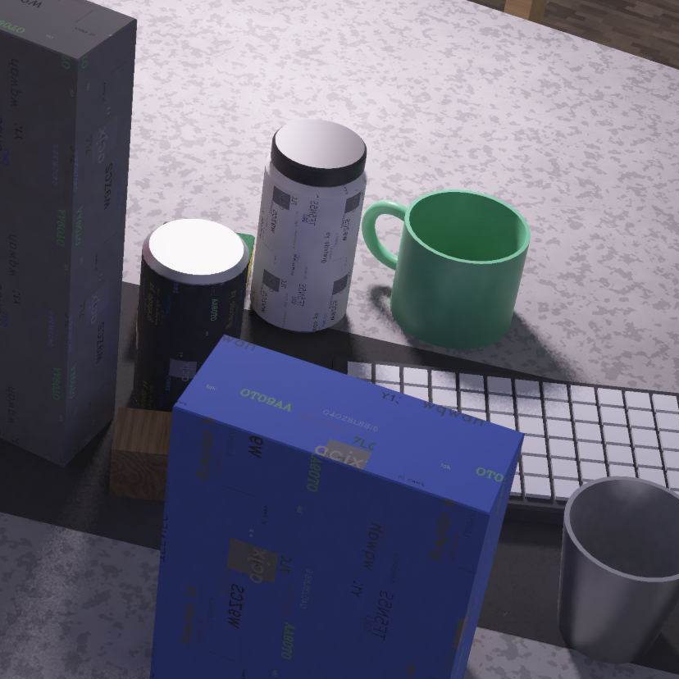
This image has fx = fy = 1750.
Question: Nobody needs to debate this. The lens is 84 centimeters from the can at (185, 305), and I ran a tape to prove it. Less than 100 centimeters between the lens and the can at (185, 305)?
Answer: yes

